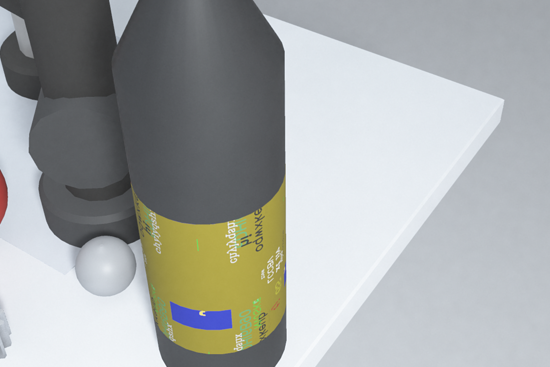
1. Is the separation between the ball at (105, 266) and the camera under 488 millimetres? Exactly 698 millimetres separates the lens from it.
no
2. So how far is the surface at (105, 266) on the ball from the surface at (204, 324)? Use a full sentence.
Going straight from the surface at (105, 266) on the ball to the surface at (204, 324) covers 126 millimetres.
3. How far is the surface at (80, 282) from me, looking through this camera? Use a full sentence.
The camera sees the surface at (80, 282) at a depth of 711 millimetres.
